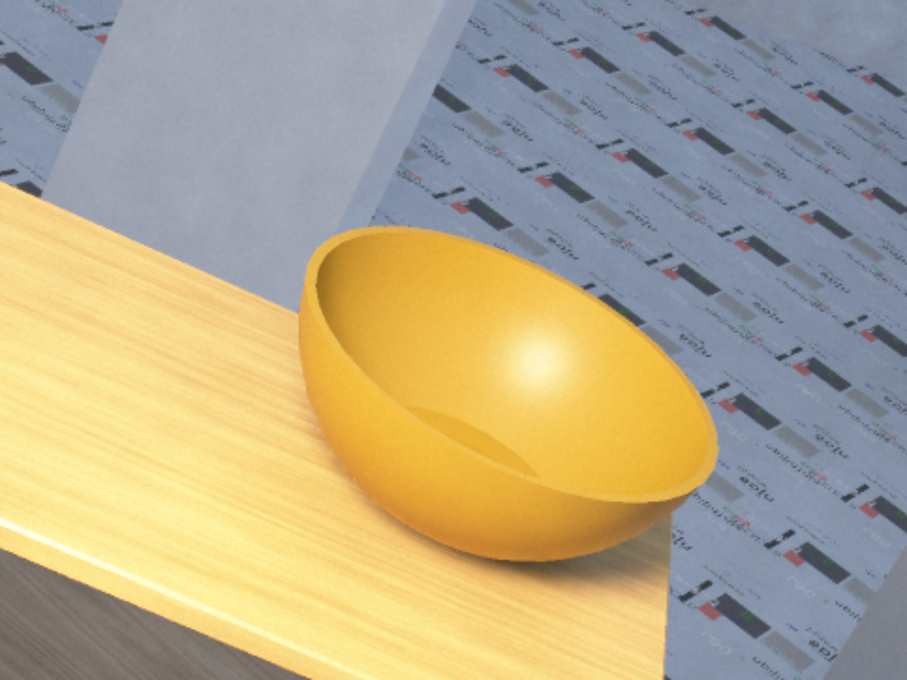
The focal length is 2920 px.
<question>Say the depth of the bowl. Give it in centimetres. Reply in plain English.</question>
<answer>The distance from the camera to the bowl is 82.9 centimeters.</answer>
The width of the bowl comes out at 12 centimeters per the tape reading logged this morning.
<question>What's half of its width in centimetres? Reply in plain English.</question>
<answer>That would be 6 centimeters.</answer>
